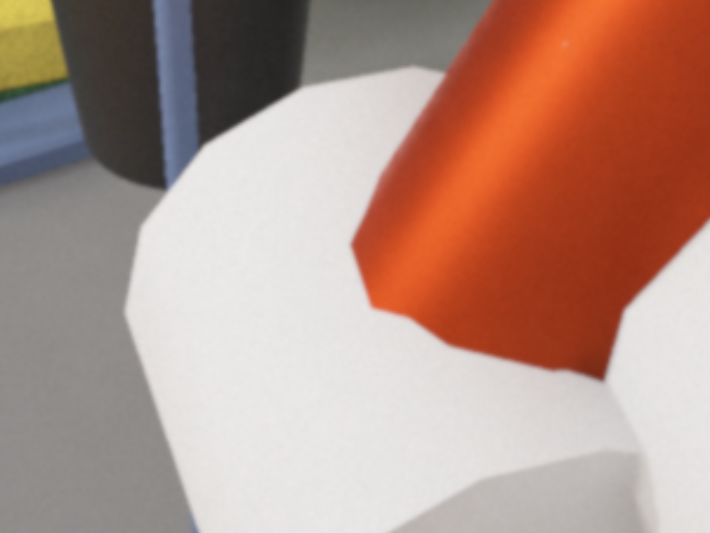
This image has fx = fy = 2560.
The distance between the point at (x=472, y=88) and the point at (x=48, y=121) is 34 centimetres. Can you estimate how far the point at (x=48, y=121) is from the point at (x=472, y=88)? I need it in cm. It comes to 34 centimetres.
